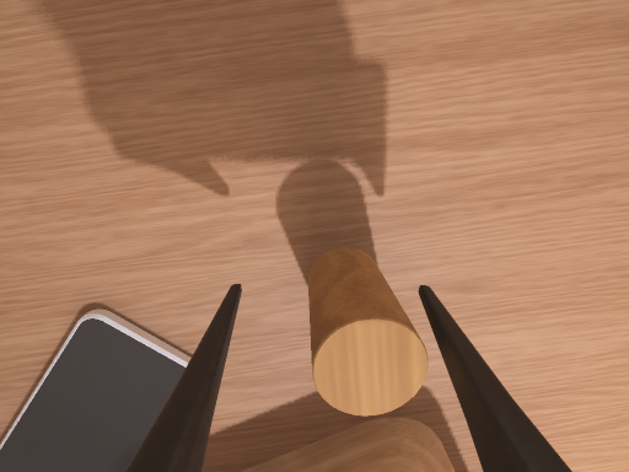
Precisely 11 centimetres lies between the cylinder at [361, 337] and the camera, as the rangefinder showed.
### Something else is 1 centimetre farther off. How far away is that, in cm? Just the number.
12

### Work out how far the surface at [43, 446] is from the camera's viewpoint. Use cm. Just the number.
19.9

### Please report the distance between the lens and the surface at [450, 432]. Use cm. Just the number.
21.8

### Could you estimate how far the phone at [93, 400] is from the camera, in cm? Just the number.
19.1

